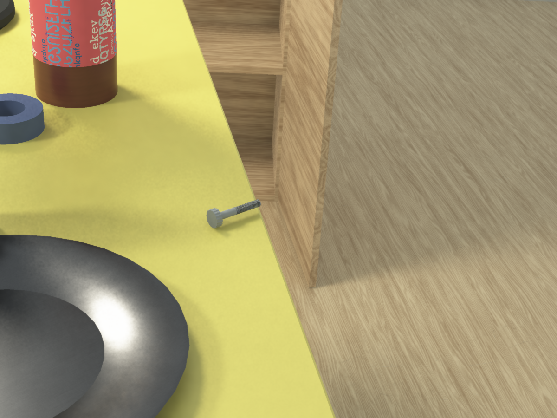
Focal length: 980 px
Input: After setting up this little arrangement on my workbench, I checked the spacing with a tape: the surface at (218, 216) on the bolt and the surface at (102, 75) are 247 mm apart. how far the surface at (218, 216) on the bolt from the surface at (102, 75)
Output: 247 mm
